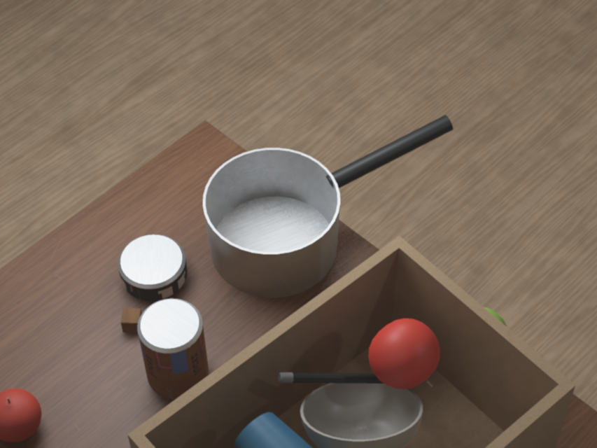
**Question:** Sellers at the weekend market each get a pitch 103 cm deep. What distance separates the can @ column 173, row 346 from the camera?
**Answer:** approximately 137 cm

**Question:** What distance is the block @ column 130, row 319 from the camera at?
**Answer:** approximately 150 cm

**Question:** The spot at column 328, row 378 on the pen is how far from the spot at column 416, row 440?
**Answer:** approximately 16 cm

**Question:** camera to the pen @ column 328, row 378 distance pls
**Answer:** approximately 132 cm

